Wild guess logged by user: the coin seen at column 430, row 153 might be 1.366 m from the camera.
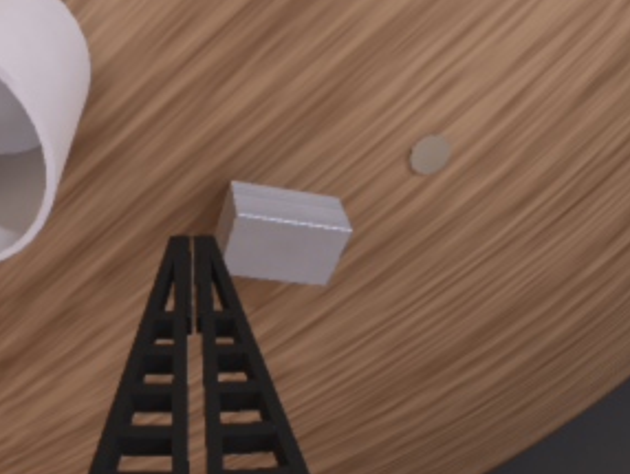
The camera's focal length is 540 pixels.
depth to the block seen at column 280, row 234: 0.258 m
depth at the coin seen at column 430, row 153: 0.283 m
